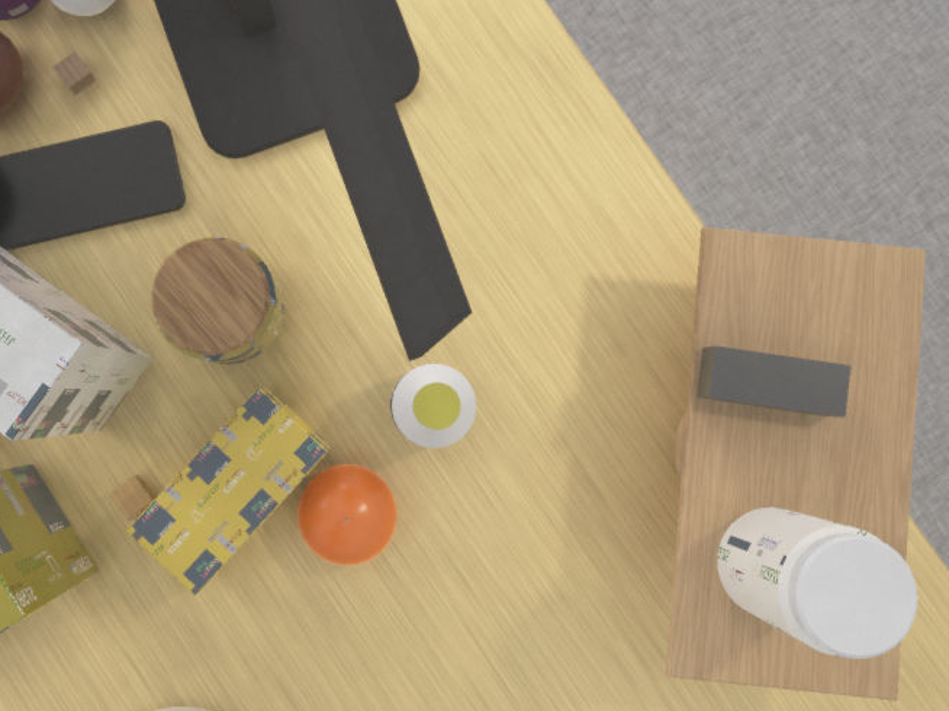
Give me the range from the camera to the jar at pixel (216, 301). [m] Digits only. 0.75
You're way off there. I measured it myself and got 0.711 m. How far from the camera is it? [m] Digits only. 0.711
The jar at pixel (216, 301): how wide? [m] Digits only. 0.075
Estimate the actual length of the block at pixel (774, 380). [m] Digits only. 0.083
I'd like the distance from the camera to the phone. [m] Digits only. 0.807
